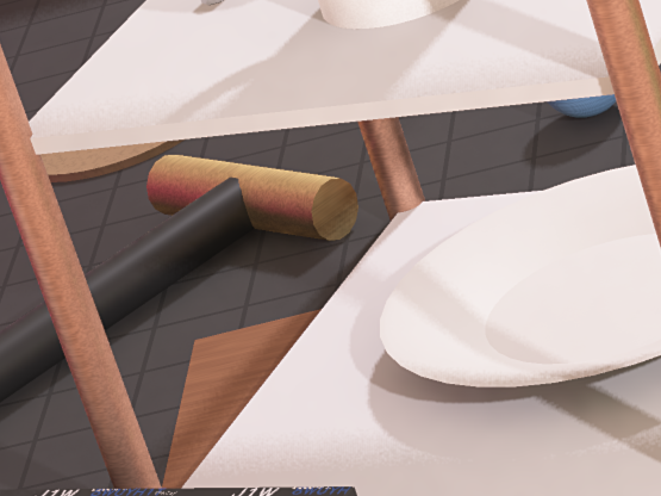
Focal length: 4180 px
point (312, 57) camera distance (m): 1.5
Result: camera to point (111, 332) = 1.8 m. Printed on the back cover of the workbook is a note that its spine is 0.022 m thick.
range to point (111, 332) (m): 1.8
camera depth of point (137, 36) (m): 1.6
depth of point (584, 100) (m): 1.83
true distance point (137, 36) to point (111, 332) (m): 0.23
